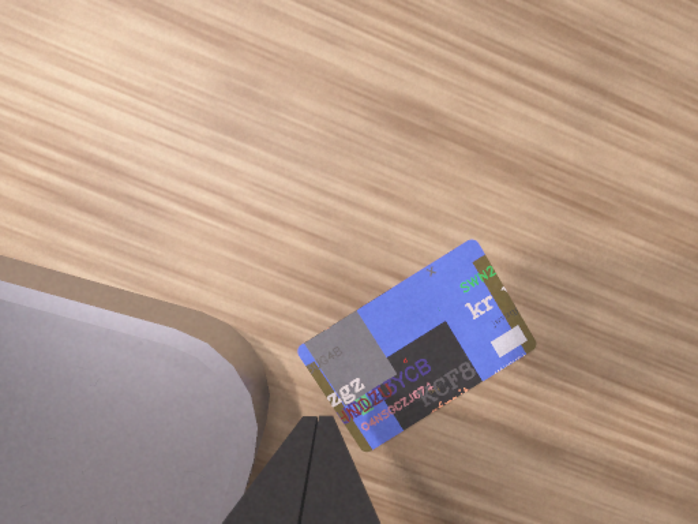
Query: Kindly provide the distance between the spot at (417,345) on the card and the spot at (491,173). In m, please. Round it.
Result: 0.08 m.
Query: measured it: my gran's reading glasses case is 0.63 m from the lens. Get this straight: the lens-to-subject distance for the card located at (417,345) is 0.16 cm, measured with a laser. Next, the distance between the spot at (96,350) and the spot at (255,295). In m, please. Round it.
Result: 0.06 m.
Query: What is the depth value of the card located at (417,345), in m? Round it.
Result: About 0.16 m, going by the photo. Is 0.16 cm a typo?
